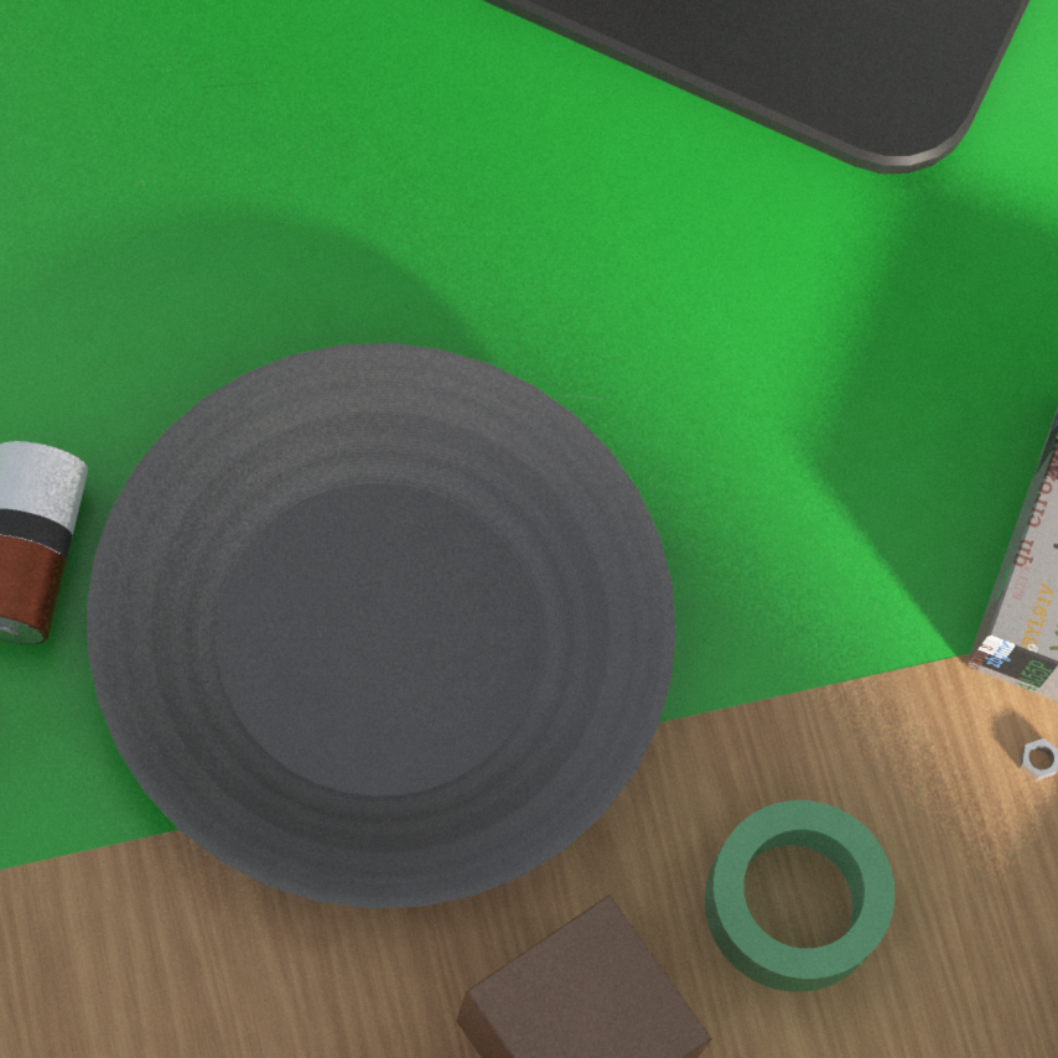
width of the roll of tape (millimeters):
47
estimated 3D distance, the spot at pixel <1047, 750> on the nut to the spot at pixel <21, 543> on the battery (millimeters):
284
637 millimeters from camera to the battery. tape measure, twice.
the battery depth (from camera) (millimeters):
637
